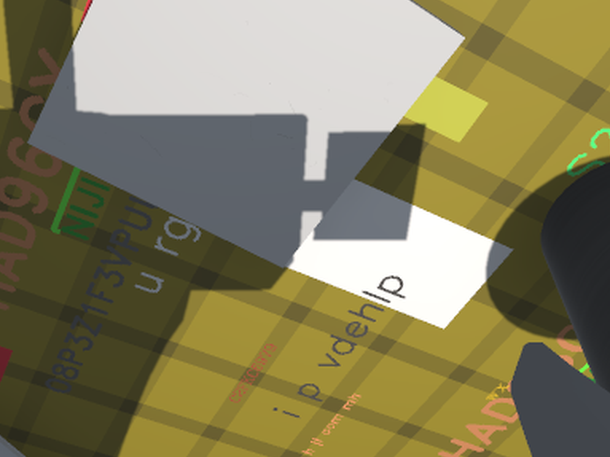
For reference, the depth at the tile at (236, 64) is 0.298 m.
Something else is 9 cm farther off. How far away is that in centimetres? 38.8 cm
